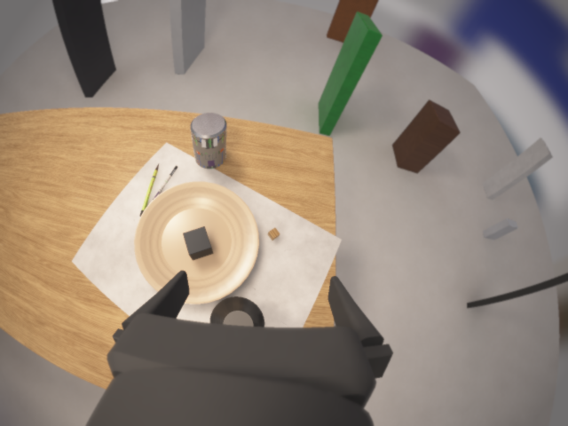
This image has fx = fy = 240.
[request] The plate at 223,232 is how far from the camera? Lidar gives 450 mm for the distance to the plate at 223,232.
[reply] 450 mm
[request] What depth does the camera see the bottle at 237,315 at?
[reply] approx. 215 mm
